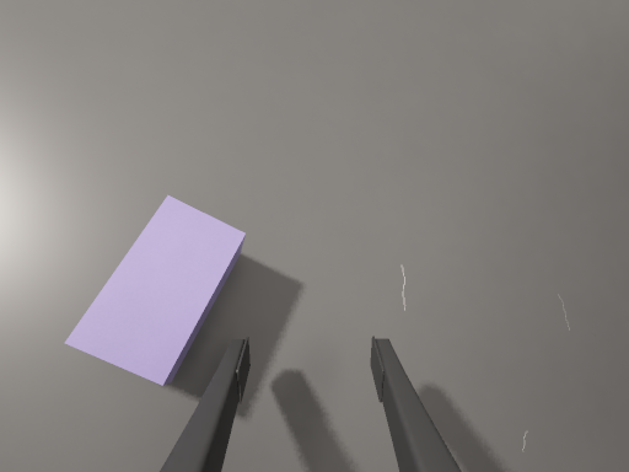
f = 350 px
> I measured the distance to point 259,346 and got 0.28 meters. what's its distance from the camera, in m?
0.28 meters
